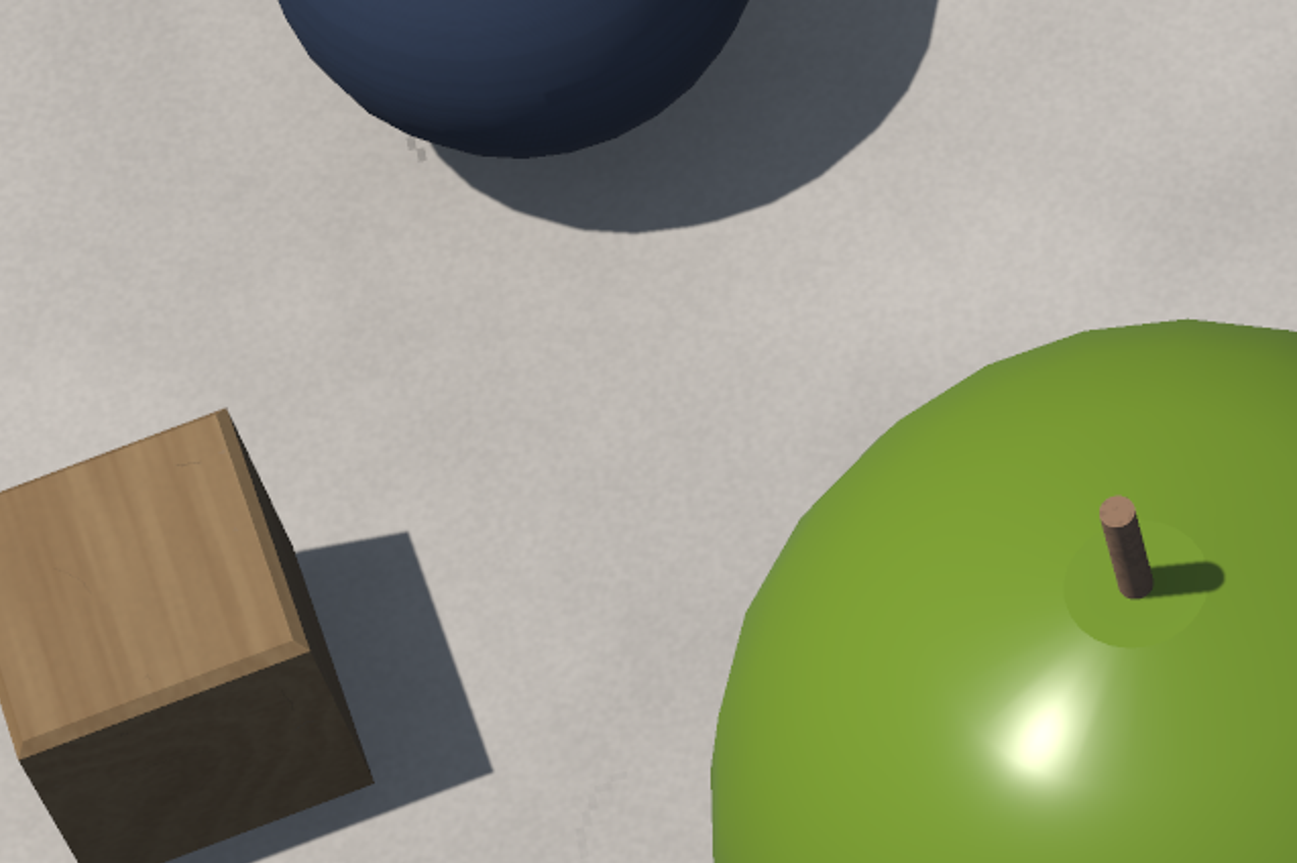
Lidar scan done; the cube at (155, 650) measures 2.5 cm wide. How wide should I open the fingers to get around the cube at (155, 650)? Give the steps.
True size ≈ 2.5 cm (as stated)
So the width is 2.5 cm.
